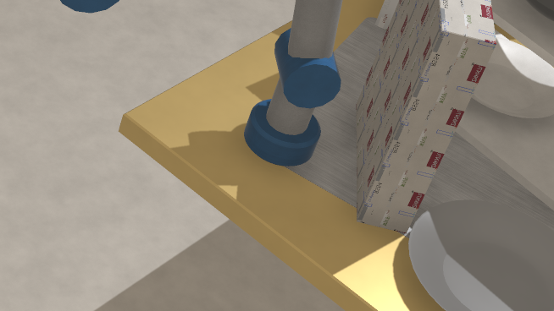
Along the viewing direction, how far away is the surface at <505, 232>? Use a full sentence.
In camera coordinates, the surface at <505, 232> has a depth of 1.65 meters.
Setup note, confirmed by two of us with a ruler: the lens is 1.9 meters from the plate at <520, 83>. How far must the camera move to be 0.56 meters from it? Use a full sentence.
That would be 1.34 meters.
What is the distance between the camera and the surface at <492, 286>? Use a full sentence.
The camera depth at the surface at <492, 286> is 1.62 meters.
